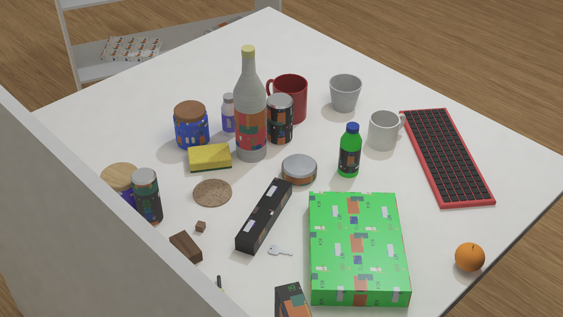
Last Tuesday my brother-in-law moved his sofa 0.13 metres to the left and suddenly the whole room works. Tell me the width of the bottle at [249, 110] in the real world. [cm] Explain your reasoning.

Distance ≈ 139.8 cm
Opposite edges: (233, 103), (266, 103)
Apparent span = 266 − 233 = 33 px
Focal length ≈ 610 px
Real span = distance × apparent span ÷ focal length = 139.8 × 33 ÷ 610 = 7.6 cm
